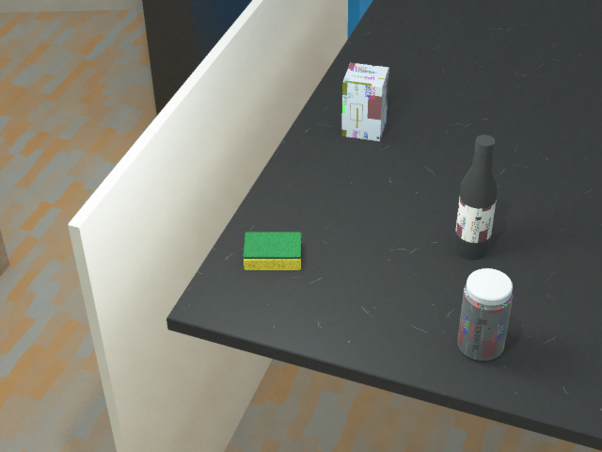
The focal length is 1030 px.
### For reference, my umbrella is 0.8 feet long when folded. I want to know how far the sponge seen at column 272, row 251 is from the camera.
5.7 feet.

